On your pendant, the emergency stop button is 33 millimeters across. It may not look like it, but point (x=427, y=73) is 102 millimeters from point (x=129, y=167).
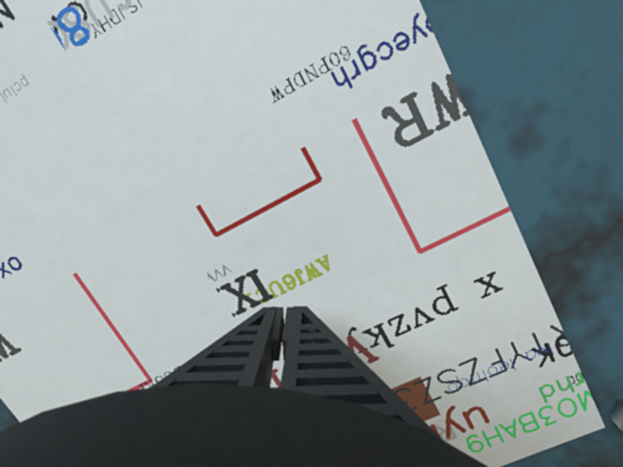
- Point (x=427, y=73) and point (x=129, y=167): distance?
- 102 millimeters
